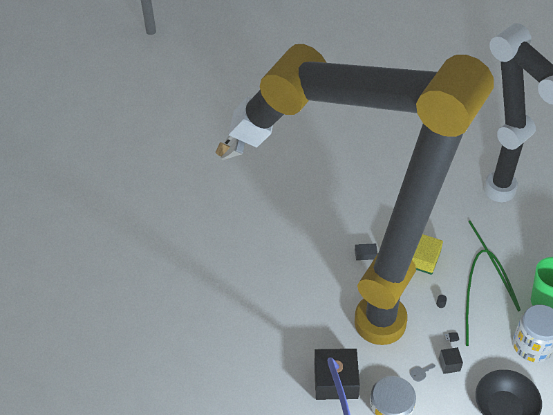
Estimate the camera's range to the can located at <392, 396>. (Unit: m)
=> approximately 1.61 m
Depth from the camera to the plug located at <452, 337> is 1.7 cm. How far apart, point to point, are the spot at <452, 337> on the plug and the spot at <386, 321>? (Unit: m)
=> approximately 0.14 m
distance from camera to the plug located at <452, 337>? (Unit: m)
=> That 1.7 cm doesn't fit this picture. I'd estimate 1.72 m.
